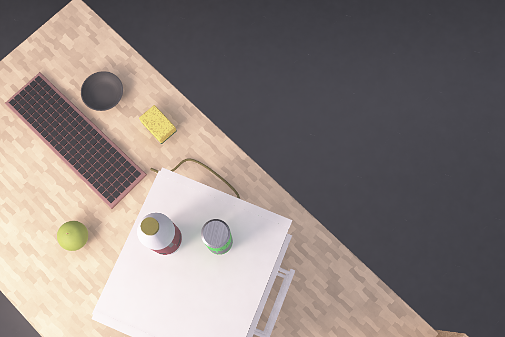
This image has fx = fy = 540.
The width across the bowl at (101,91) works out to 116 mm.
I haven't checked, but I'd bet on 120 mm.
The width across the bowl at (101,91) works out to 116 mm.
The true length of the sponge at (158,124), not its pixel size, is 95 mm.
